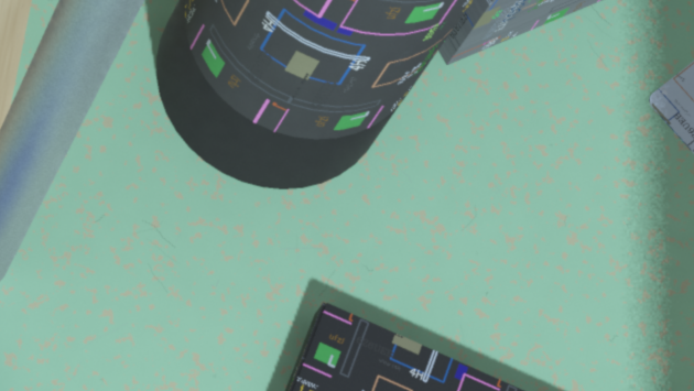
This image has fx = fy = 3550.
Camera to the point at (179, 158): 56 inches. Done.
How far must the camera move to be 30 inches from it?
26 inches
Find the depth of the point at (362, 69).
52.2 inches
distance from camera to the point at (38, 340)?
54.1 inches
